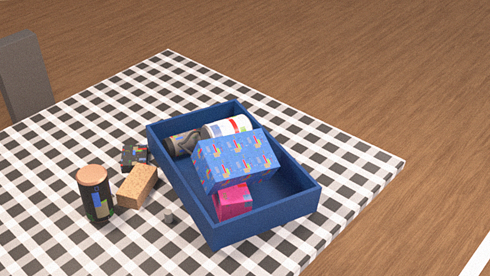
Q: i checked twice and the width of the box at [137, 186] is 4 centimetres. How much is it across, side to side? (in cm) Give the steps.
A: Real size = 4.0 cm (from the question)
So the width is 4.0 cm.
